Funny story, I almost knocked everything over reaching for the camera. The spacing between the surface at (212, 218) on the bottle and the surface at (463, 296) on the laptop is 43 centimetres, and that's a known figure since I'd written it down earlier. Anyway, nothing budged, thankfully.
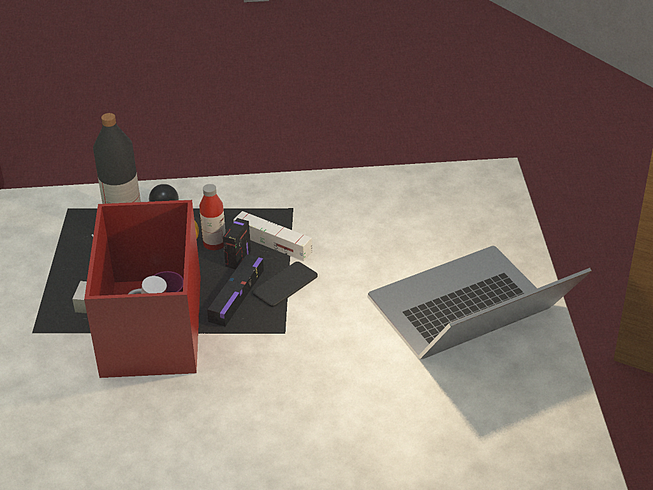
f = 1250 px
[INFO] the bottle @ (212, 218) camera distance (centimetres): 205
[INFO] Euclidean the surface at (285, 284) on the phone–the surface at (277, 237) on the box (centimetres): 9
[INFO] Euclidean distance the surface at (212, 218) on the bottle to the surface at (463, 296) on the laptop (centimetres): 43
